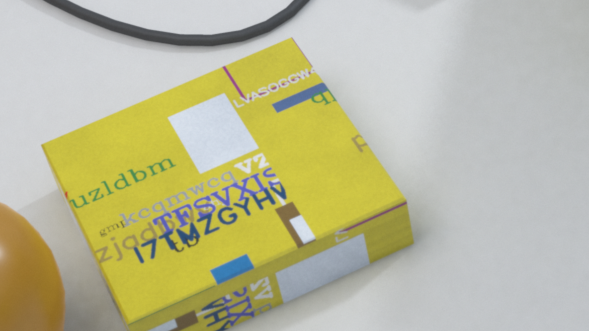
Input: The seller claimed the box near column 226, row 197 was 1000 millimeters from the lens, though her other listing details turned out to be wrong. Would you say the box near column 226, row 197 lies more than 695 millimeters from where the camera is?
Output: No.
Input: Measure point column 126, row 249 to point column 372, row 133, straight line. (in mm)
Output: ~95 millimeters.
